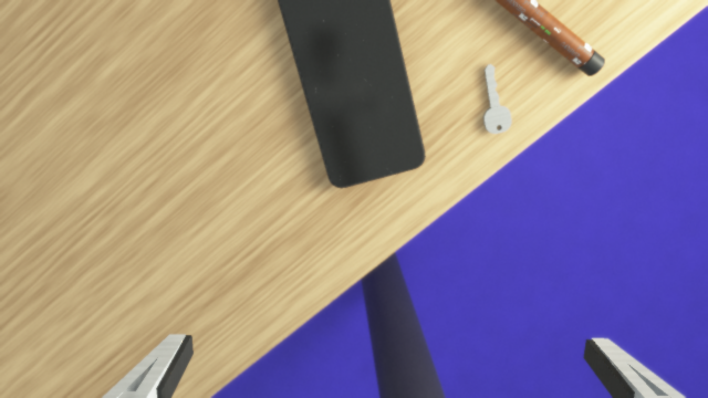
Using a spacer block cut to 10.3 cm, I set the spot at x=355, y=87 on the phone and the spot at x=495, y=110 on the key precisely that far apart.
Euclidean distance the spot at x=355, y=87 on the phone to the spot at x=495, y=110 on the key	10.3 cm
